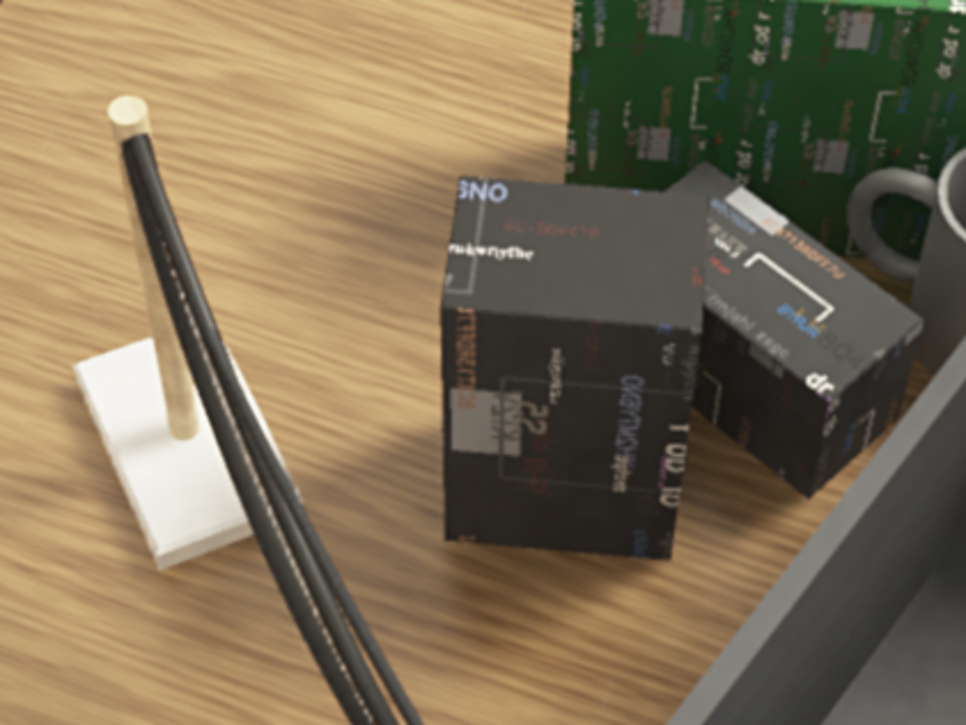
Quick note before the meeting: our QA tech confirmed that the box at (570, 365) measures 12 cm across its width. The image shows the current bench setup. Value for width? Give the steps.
Real size ≈ 12.0 cm, as given
Answer: 12.0 cm
